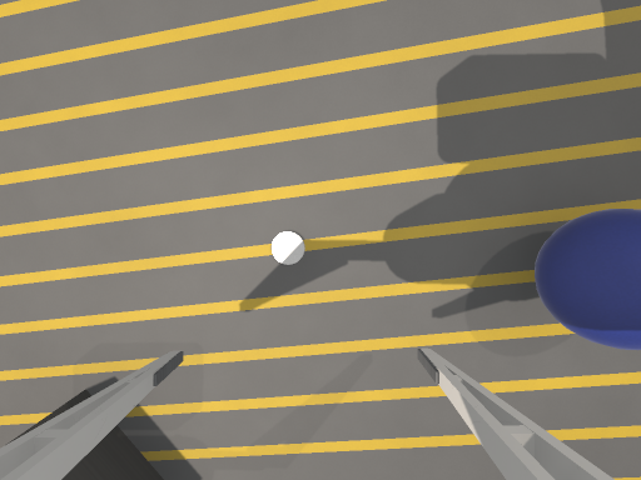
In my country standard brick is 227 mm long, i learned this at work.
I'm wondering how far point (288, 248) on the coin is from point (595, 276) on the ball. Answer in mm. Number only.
129

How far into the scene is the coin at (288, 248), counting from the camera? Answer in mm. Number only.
170

